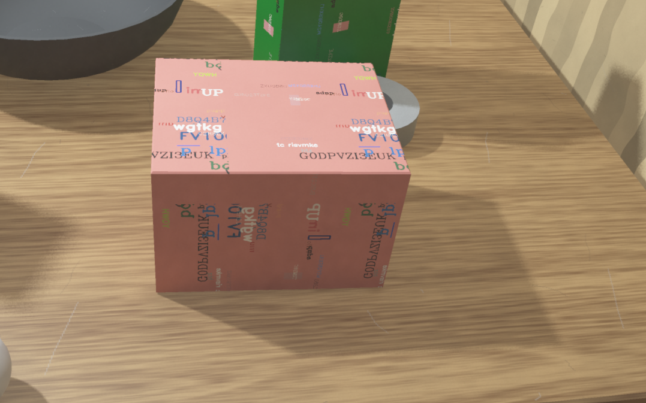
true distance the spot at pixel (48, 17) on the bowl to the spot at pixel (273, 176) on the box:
32.6 cm.
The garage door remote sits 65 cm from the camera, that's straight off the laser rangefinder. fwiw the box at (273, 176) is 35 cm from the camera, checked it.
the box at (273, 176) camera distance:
35 cm.
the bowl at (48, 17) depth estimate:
58.2 cm.
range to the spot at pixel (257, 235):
37.4 cm.
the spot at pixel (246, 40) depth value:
59.8 cm.
